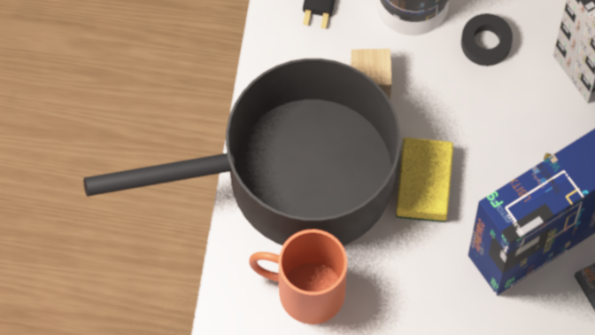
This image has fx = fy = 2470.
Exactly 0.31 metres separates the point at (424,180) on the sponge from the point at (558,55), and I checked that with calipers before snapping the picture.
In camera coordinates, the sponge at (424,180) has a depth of 3.87 metres.
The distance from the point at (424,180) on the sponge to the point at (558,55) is 0.31 metres.
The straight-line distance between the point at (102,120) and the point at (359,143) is 1.34 metres.
